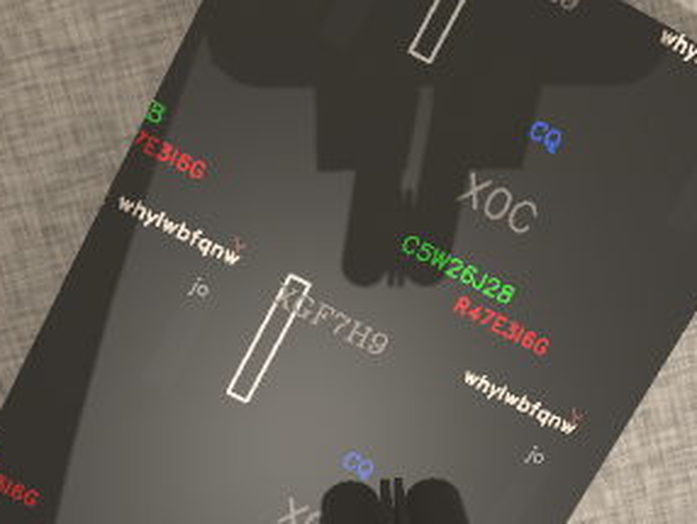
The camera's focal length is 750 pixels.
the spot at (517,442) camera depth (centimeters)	21.5
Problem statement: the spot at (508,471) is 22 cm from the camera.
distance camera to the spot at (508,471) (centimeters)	22
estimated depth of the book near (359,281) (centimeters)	20.5
